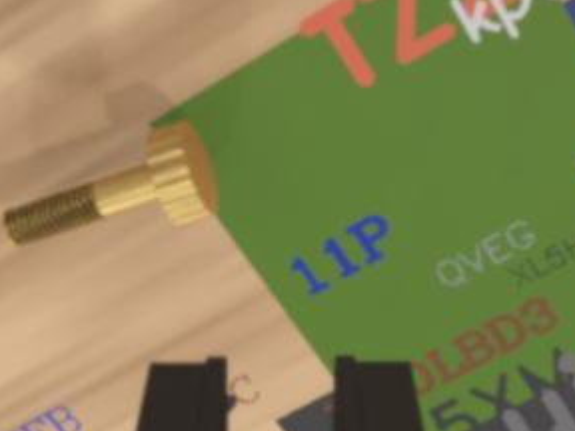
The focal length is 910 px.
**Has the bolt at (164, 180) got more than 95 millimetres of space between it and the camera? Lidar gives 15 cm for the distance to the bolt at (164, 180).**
Yes.

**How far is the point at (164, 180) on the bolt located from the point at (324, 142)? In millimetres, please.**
31 millimetres.

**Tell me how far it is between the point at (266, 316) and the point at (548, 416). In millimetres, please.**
61 millimetres.

